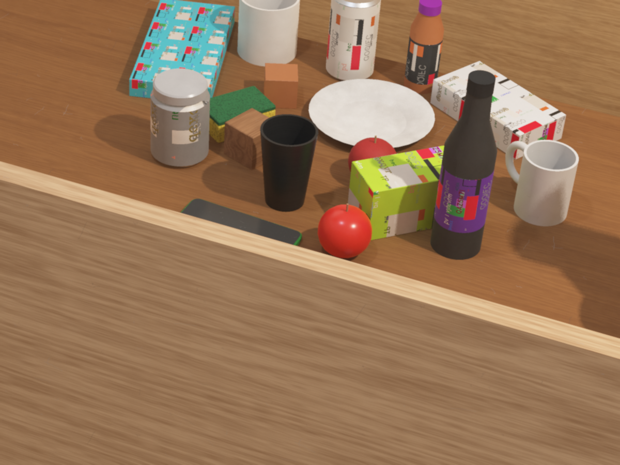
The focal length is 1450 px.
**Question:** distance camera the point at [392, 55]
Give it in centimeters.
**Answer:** 235.3 centimetres.

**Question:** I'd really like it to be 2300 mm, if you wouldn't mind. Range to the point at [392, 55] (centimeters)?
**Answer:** 235.3 centimetres.

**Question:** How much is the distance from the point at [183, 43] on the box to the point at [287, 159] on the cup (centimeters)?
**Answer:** 37.9 centimetres.

